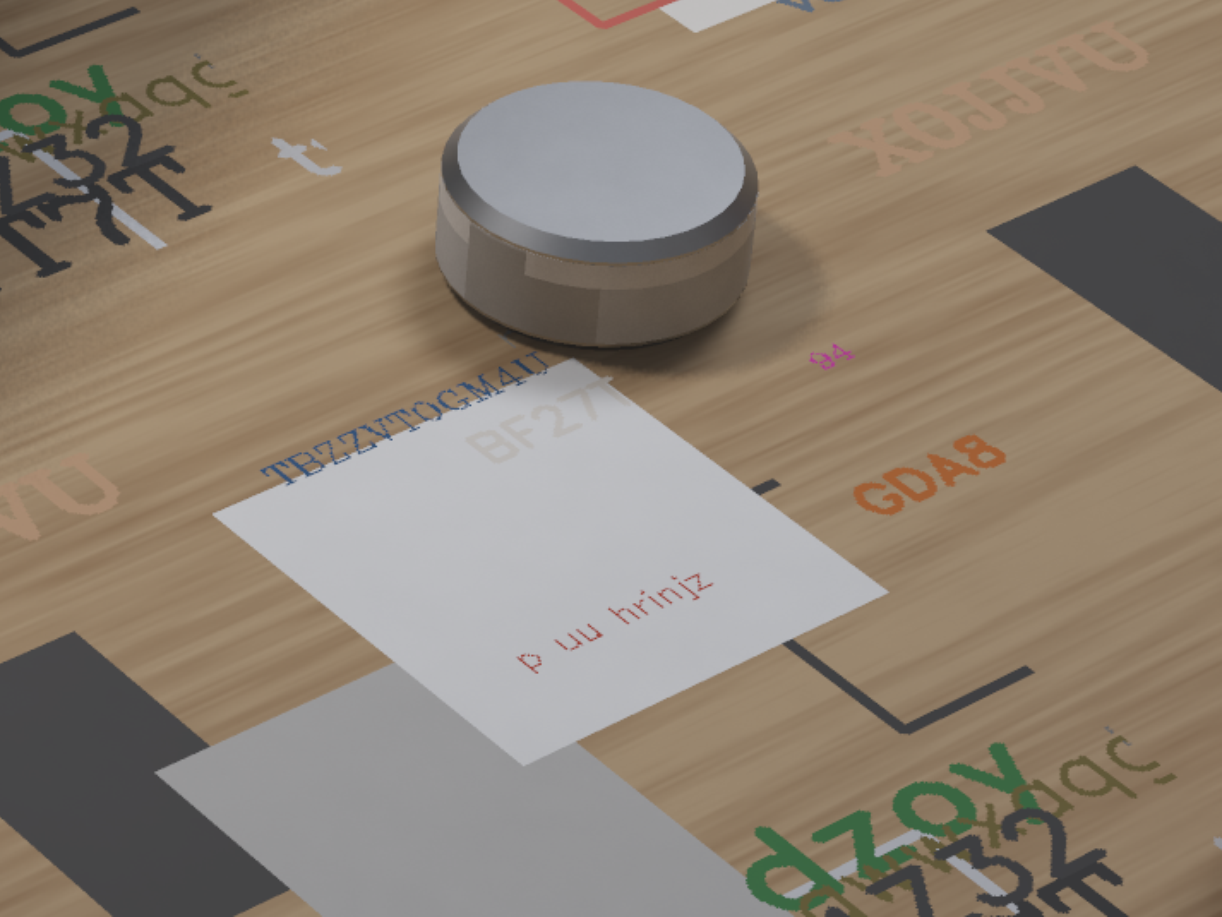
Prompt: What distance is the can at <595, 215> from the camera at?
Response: ~1.7 m.

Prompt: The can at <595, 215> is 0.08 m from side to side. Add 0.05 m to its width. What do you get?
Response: 0.13 m.

